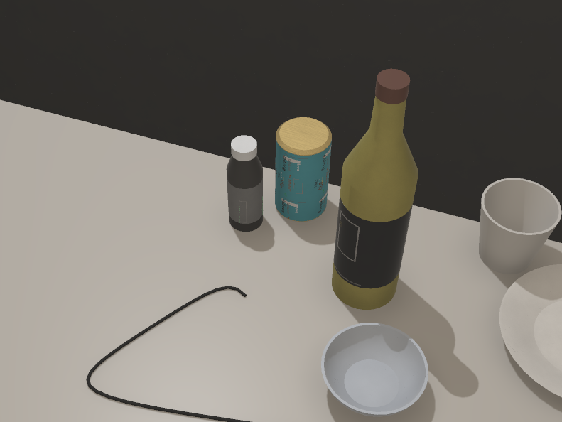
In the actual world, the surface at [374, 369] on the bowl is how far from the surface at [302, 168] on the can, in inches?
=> About 9.6 inches, straight-line.
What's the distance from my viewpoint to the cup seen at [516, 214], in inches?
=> Somewhere near 38.9 inches.
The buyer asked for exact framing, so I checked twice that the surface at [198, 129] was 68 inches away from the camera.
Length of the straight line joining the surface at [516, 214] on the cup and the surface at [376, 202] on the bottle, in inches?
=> Straight line: 11.2 inches.
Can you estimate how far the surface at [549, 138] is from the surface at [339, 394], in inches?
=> 29.6 inches
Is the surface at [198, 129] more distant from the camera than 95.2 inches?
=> No.
